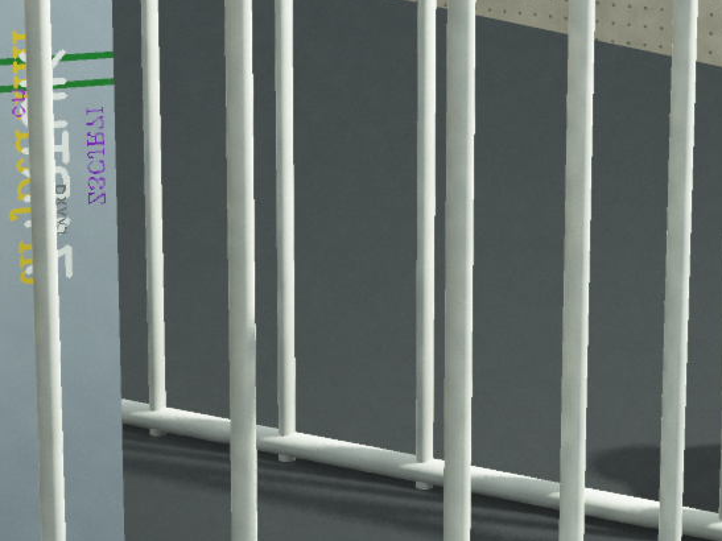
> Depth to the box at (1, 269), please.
723 mm
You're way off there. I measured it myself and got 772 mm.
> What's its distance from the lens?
772 mm
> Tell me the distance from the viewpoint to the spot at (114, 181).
778 mm
